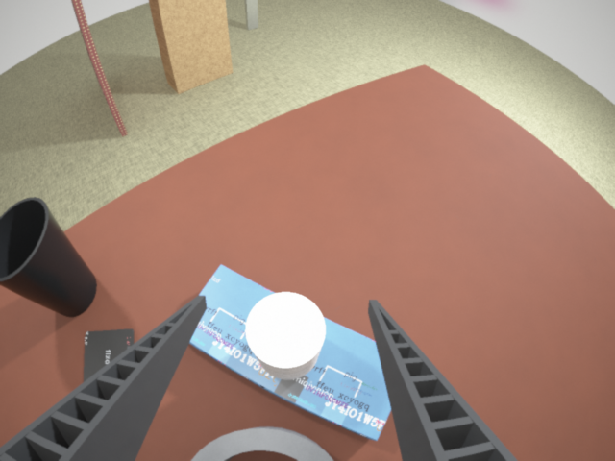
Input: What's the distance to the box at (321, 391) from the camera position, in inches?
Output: 7.8 inches
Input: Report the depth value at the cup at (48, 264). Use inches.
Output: 7.1 inches
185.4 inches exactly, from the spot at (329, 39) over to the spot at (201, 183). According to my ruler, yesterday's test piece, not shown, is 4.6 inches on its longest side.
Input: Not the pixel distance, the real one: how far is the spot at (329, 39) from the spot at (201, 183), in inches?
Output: 185.4 inches
